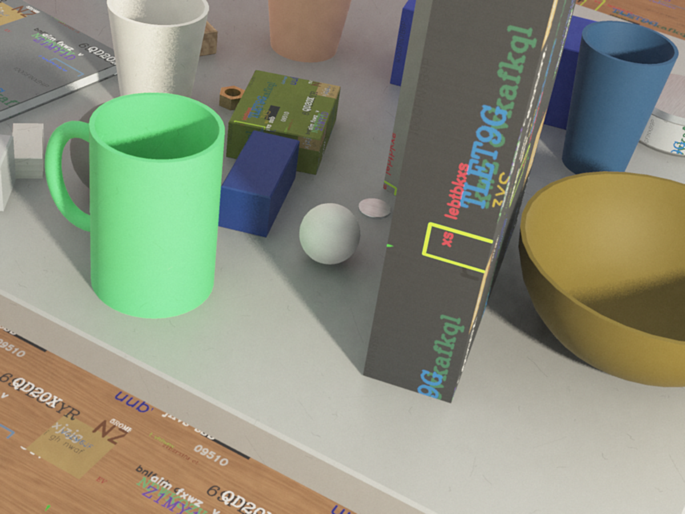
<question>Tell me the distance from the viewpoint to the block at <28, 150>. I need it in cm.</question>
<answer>77.6 cm</answer>
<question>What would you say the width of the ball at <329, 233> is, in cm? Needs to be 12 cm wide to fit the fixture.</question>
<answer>3.9 cm</answer>
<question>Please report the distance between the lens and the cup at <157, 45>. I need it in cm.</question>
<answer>81.1 cm</answer>
